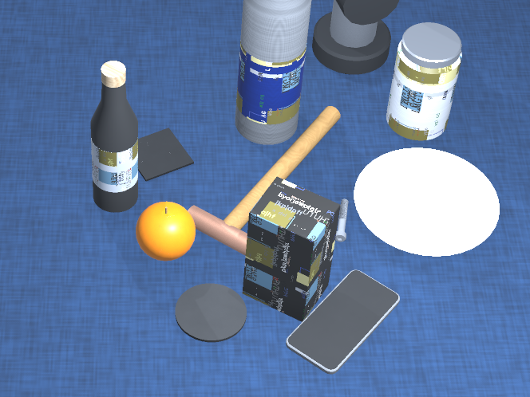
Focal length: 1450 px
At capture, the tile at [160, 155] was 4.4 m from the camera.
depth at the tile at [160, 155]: 4.4 m
